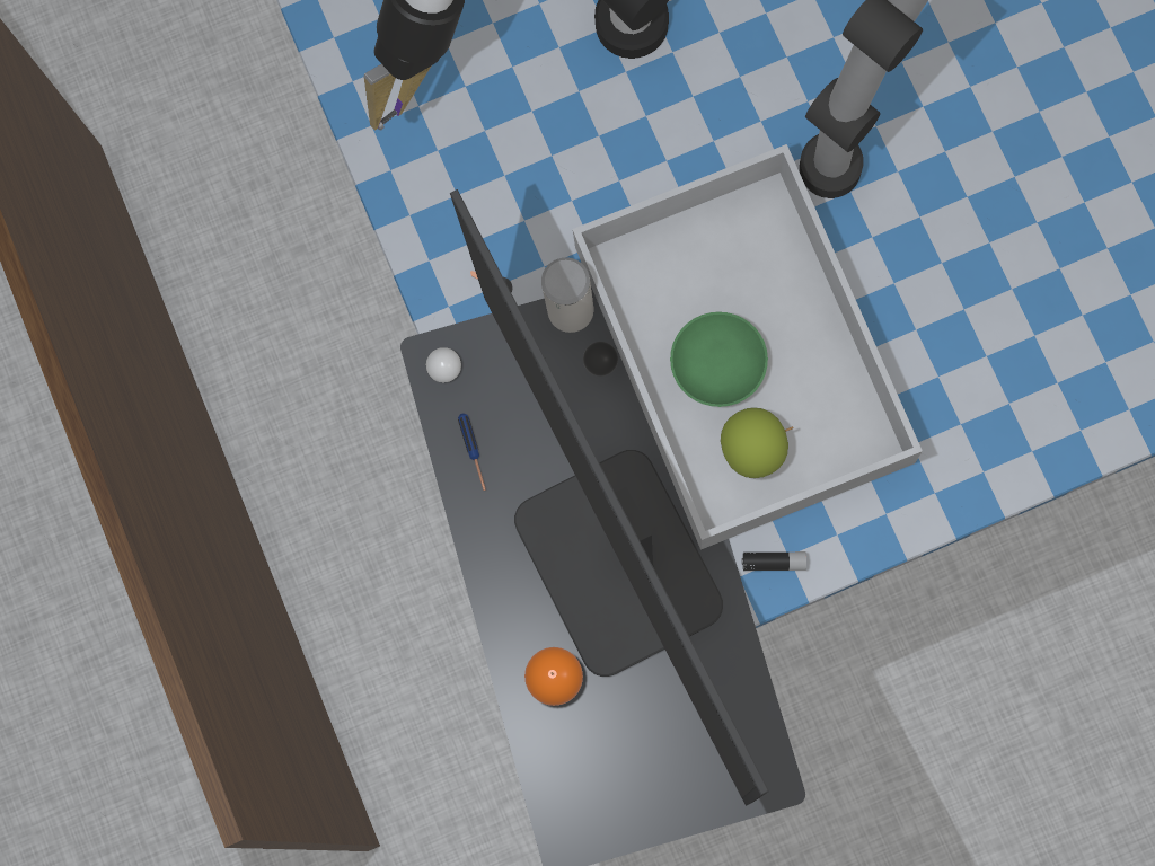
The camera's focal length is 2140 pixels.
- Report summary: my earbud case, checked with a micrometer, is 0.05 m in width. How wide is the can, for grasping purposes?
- 0.05 m
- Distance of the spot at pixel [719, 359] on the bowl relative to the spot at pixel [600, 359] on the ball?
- 0.14 m
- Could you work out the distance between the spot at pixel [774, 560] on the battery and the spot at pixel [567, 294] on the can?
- 0.37 m
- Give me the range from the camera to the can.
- 2.33 m
